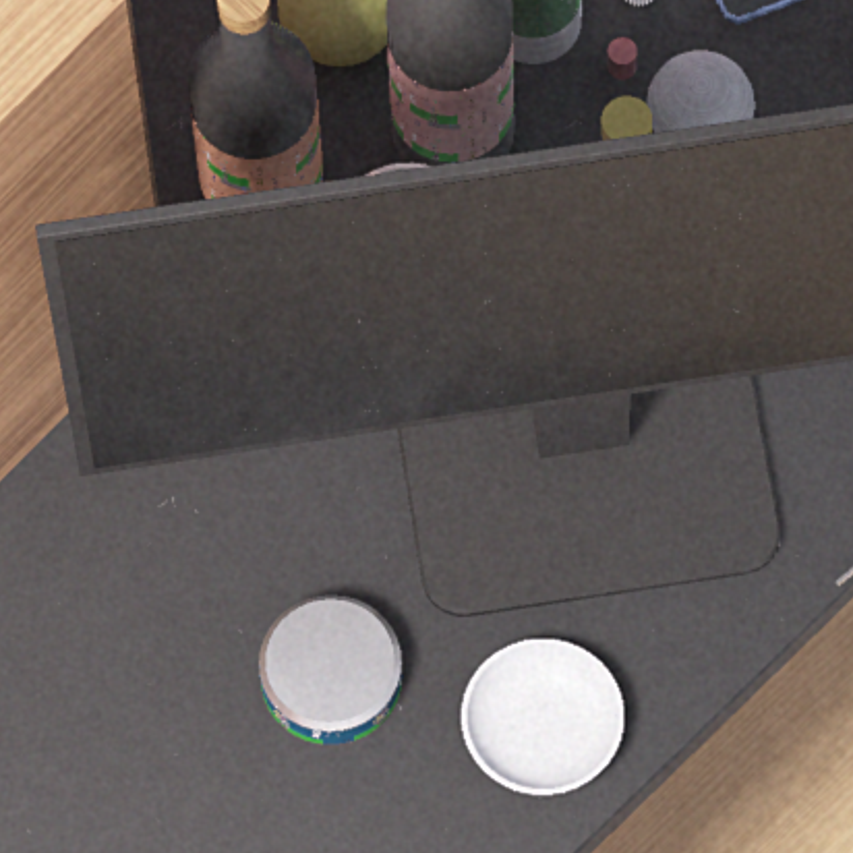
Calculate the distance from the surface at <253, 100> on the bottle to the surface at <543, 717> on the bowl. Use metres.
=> 0.41
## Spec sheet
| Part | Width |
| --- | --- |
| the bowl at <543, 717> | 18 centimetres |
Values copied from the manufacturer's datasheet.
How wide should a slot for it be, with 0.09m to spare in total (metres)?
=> 0.27
